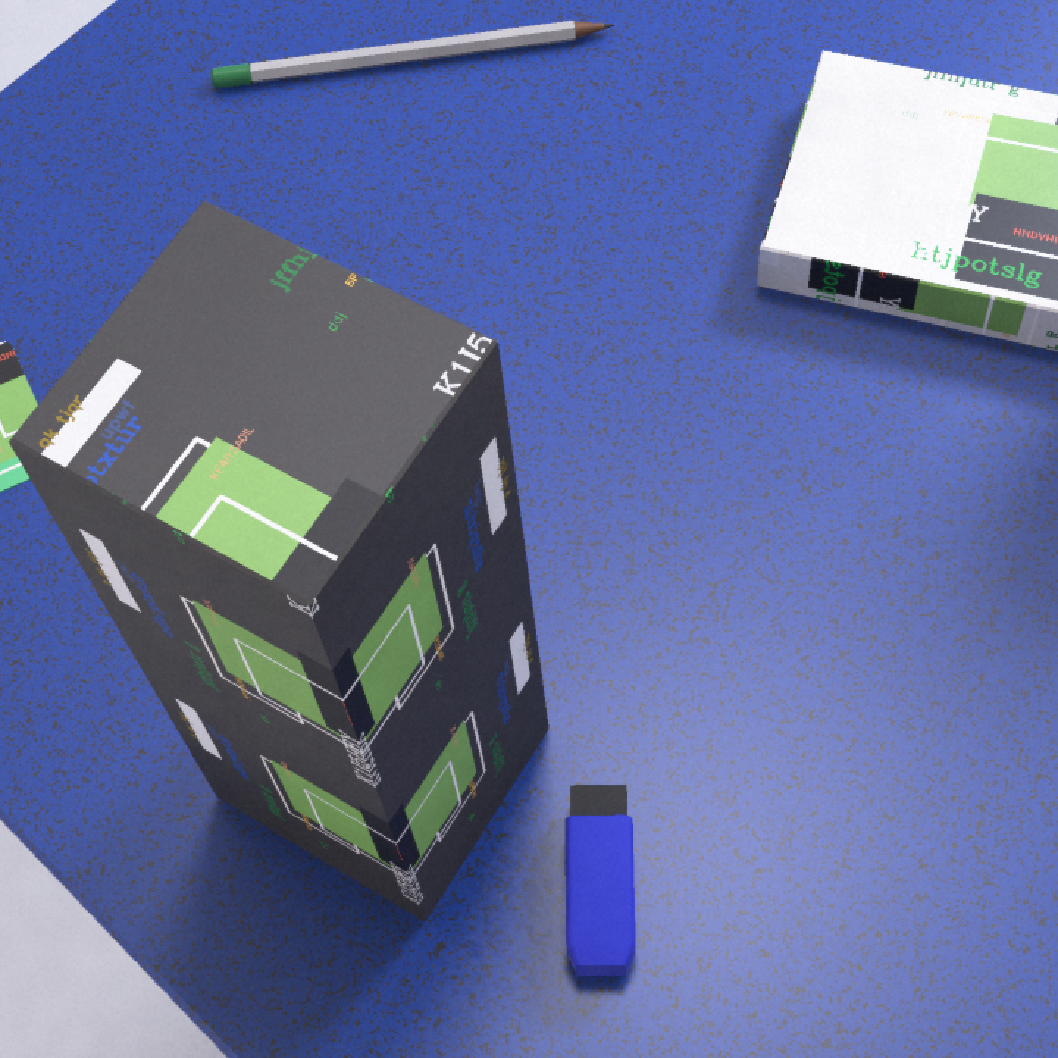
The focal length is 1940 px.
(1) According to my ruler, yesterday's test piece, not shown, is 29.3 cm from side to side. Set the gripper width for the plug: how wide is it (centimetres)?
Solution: 1.8 cm
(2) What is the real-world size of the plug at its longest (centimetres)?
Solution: 5.2 cm
